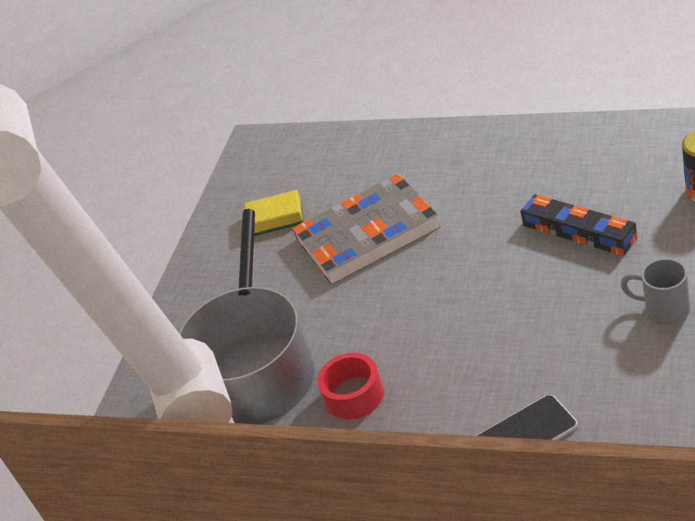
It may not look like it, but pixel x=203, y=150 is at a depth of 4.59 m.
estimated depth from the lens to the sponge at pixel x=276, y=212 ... 2.66 m
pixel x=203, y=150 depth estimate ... 4.59 m
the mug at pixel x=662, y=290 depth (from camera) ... 2.17 m
